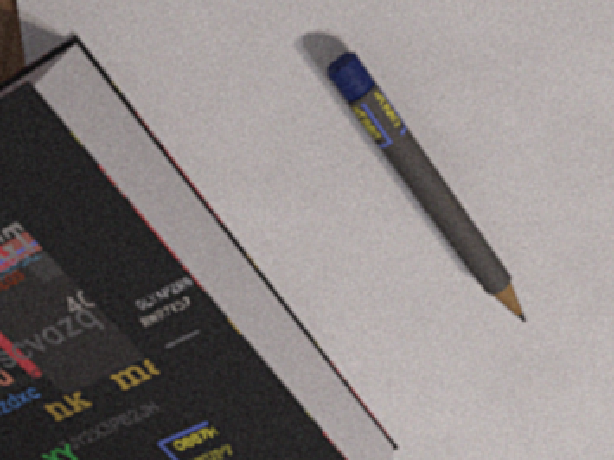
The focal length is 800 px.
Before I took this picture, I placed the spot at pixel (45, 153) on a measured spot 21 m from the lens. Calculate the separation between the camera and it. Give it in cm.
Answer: About 21 centimetres, going by the photo. Is 21 m a typo?
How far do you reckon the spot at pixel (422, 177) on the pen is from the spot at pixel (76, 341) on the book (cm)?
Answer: 11.2 centimetres
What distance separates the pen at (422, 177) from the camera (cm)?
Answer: 23.2 centimetres
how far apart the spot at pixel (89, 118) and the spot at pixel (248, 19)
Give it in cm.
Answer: 5 centimetres
